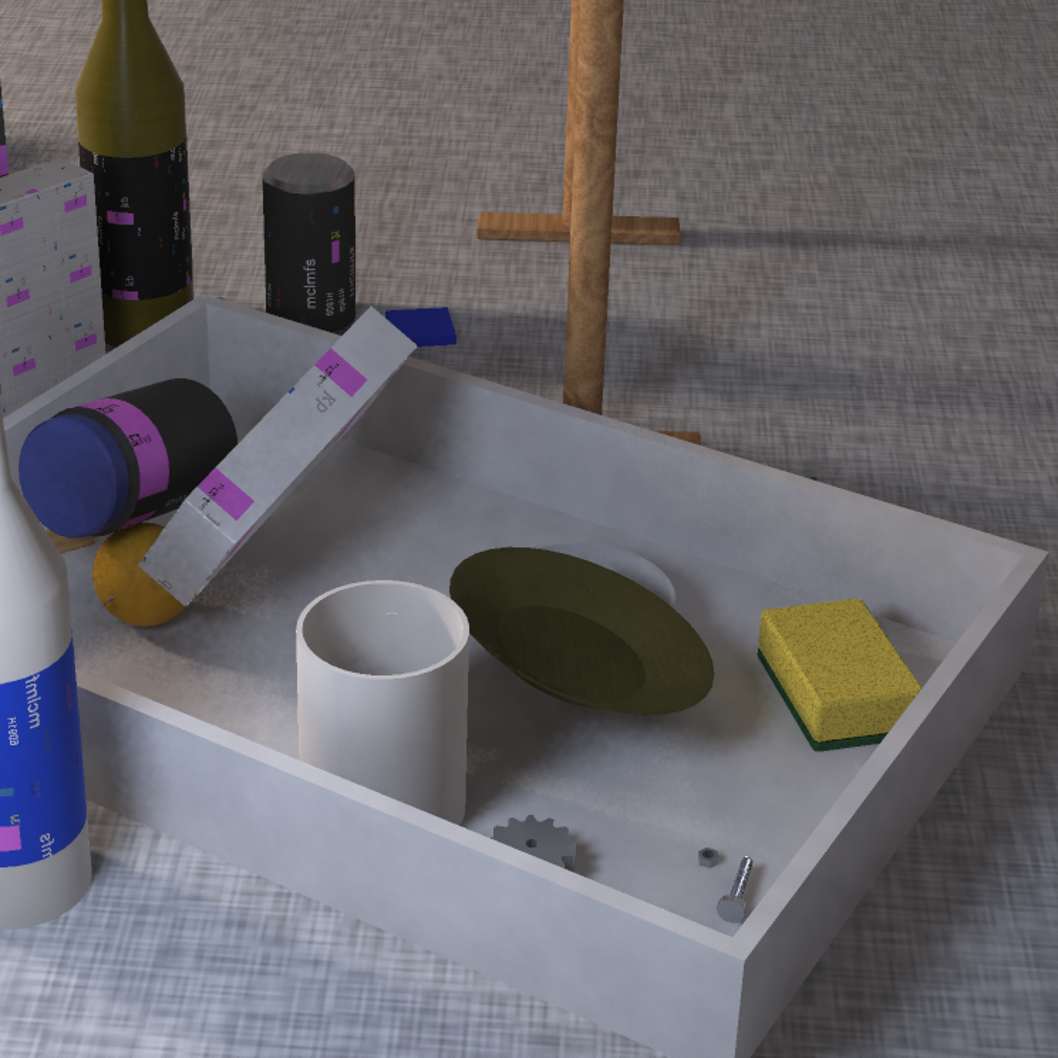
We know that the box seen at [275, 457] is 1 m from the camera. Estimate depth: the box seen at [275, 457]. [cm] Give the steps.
Depth = 100.0 cm (as stated)
There's nothing to calculate: the depth is 100.0 cm.
